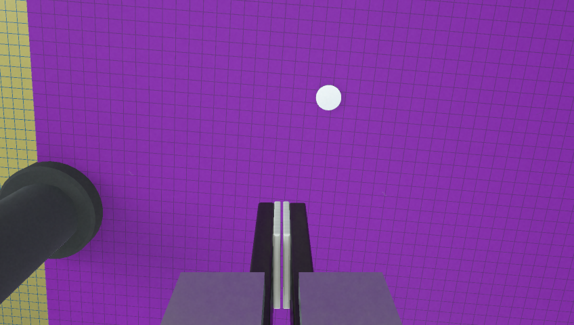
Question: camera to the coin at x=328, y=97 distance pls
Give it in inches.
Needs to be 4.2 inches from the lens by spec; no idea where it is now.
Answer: 16.2 inches

